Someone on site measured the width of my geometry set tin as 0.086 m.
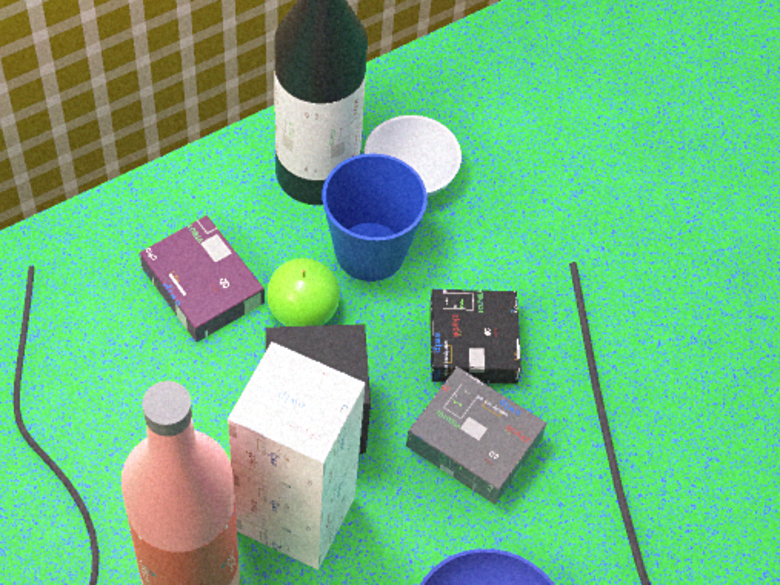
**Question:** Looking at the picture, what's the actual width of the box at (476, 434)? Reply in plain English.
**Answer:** For the box at (476, 434), the width is 0.088 m.

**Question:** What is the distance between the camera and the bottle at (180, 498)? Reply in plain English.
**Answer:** The camera sees the bottle at (180, 498) at a depth of 1.045 m.

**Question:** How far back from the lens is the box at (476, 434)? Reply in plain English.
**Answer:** The distance between the lens and the box at (476, 434) is 1.271 m.

